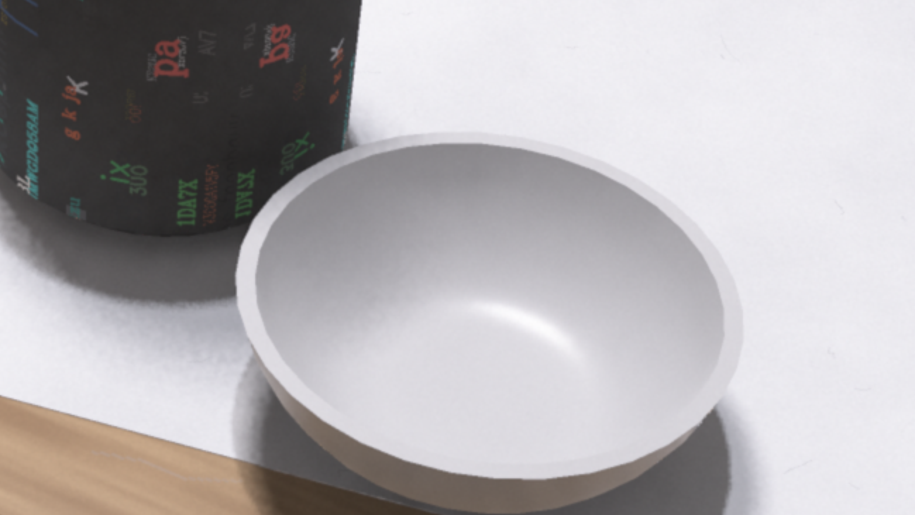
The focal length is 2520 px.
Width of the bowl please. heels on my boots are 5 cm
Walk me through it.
Depth ~ 39.0 cm
Opposite edges: (239, 261), (727, 383)
Size in the image = sqrt((727 - 239)**2 + (383 - 261)**2) = 503 px
Real size = depth * size in the image / focal length = 39.0 * 503 / 2520 = 7.8 cm
